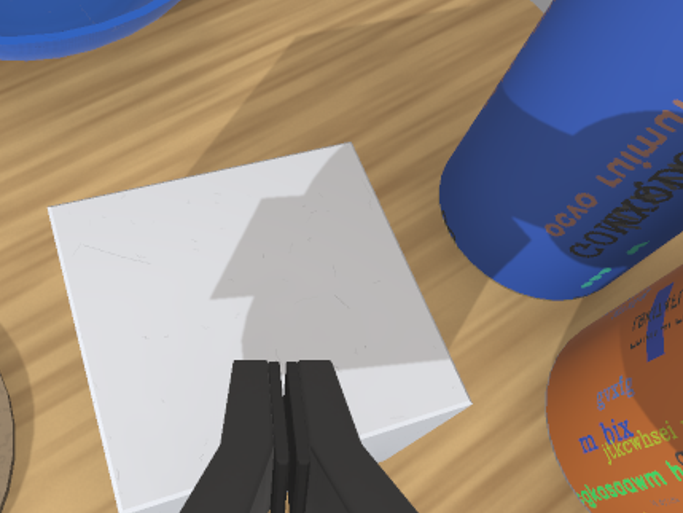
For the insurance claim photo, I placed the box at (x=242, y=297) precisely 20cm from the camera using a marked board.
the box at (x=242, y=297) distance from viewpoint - 20cm
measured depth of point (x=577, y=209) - 26.3cm
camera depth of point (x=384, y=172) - 34cm
